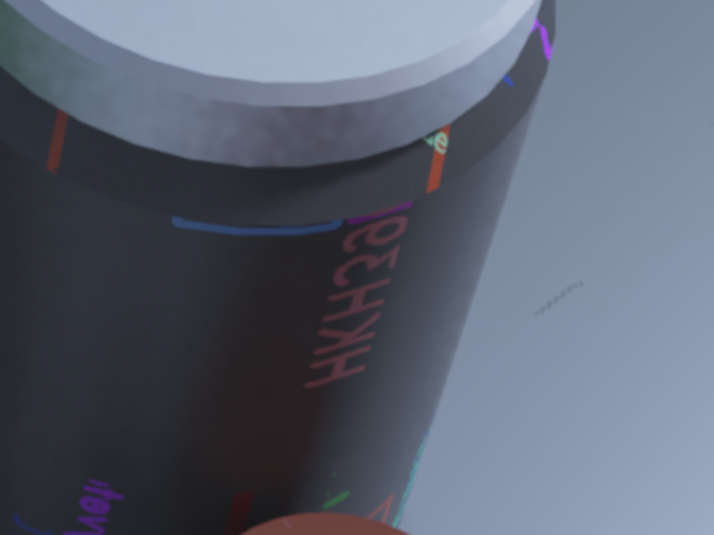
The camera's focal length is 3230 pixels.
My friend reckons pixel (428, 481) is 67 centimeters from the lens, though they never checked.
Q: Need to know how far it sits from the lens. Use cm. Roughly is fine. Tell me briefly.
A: Close to 51 centimeters.
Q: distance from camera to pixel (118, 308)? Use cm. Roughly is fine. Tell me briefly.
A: Around 40 centimeters.
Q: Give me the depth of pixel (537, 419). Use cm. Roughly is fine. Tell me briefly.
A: Depth: 52 centimeters.
